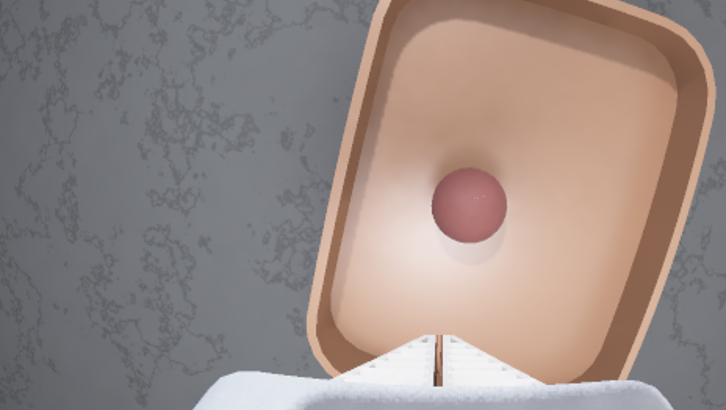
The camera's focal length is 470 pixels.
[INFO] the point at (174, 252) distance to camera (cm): 30.5
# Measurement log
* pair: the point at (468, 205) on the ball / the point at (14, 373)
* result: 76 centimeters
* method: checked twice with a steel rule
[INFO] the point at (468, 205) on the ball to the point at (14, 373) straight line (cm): 76
